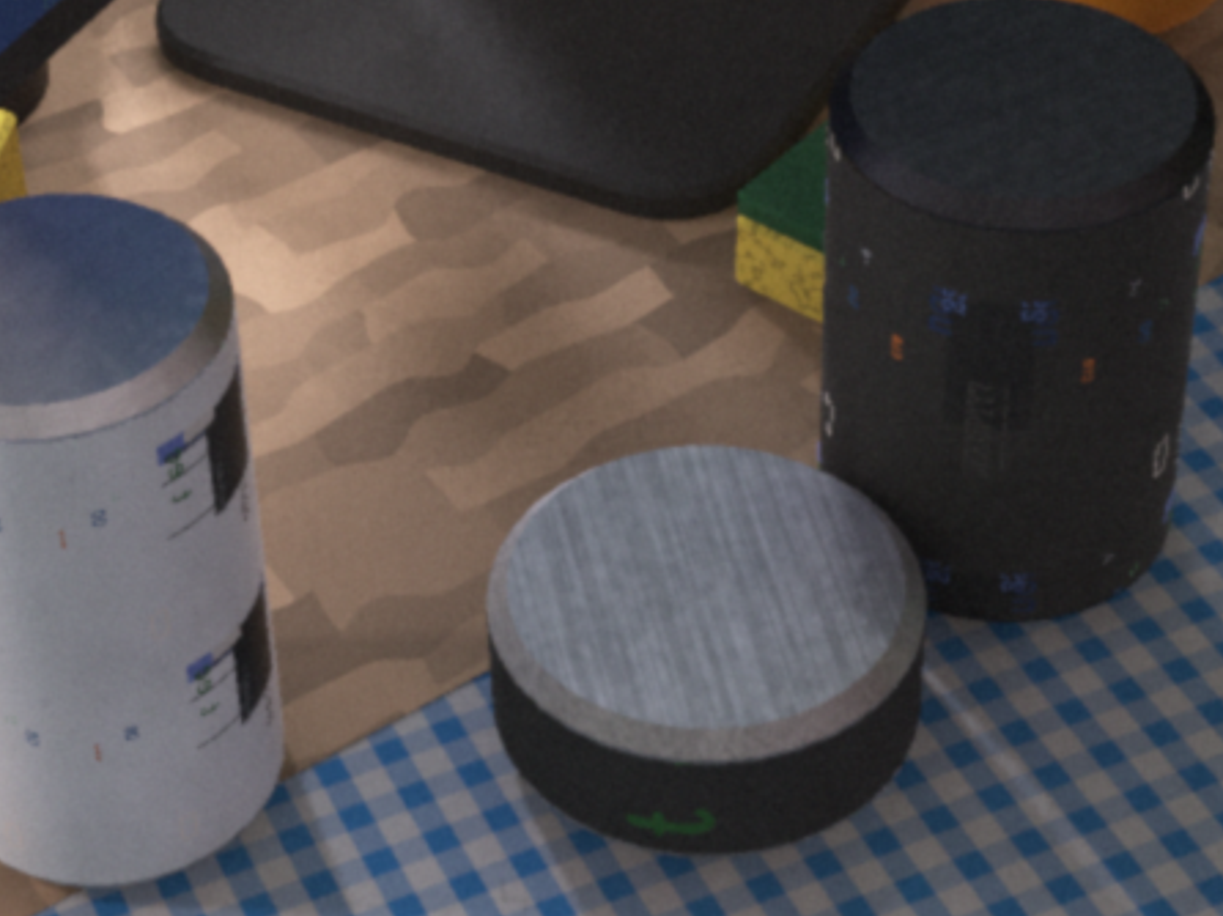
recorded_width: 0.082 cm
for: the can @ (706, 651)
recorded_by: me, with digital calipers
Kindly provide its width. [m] Roughly 0.082 metres. The 0.082 cm figure must have the wrong number or unit.
